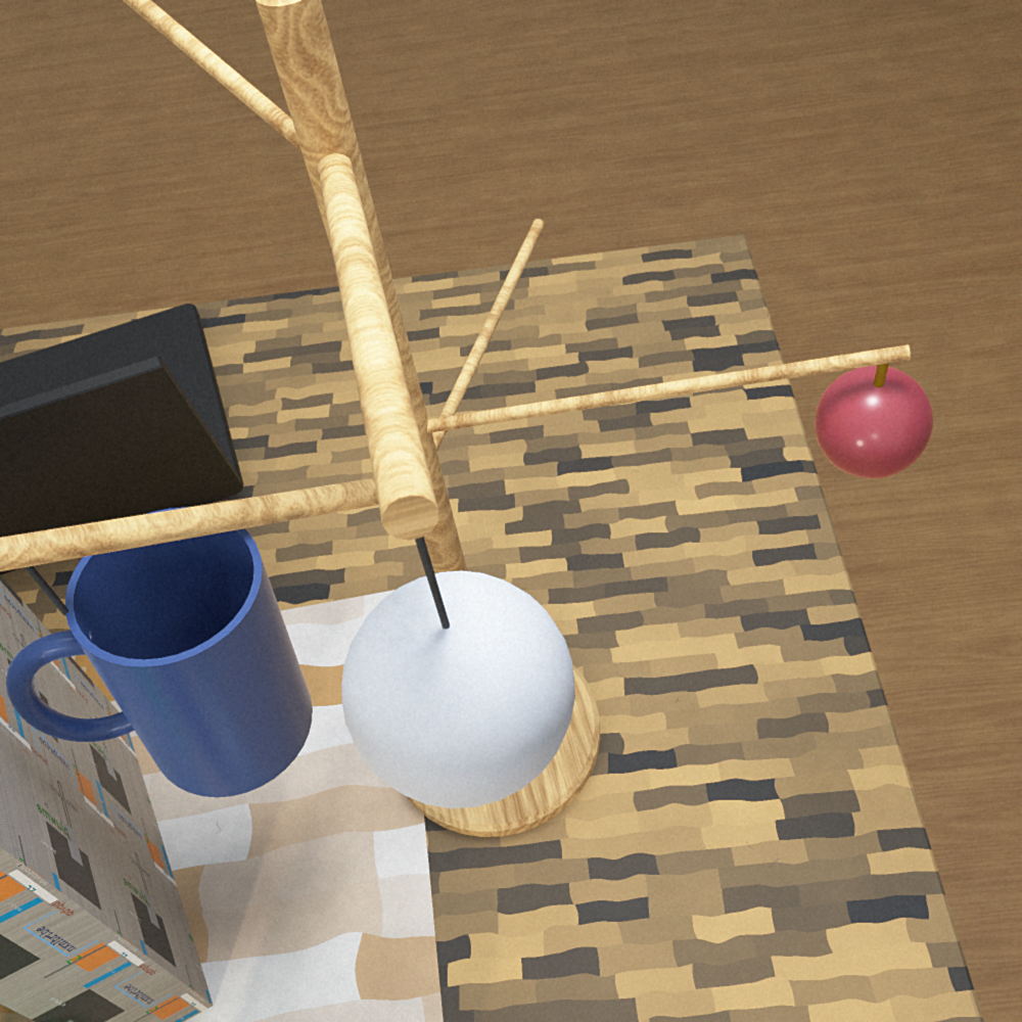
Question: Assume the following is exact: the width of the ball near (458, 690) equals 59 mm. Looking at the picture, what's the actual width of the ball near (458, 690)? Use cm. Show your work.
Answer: Actual size ≈ 5.9 cm (as stated)
Answer: 5.9 cm
